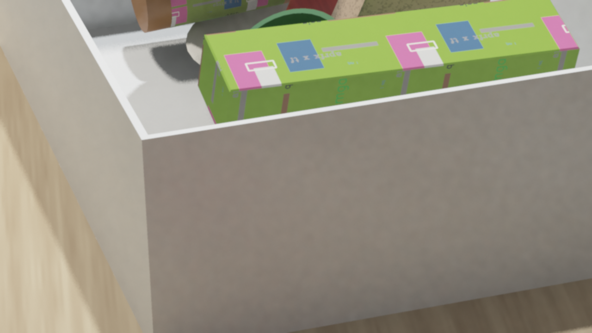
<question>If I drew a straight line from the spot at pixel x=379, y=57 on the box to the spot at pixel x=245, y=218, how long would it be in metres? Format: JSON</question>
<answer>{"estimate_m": 0.11}</answer>
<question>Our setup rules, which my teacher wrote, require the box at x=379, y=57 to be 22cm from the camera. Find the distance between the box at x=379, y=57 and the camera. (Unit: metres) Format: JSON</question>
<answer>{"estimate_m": 1.28}</answer>
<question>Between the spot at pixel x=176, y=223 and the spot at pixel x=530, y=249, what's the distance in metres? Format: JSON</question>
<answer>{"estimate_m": 0.19}</answer>
